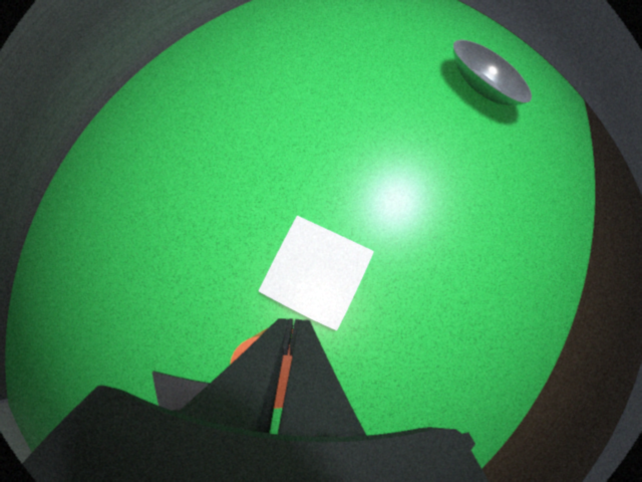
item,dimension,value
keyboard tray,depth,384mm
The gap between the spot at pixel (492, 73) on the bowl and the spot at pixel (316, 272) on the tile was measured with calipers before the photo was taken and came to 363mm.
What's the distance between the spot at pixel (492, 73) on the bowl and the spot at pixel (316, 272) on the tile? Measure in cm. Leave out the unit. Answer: 36.3
